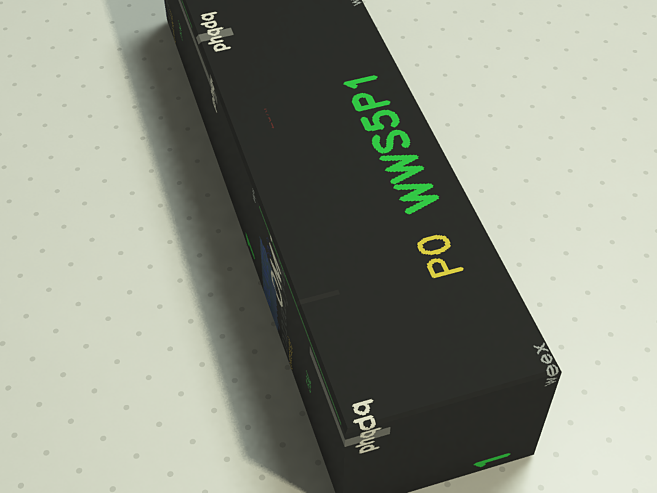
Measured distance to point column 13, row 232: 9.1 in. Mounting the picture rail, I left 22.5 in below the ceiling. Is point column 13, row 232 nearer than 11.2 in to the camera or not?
Yes
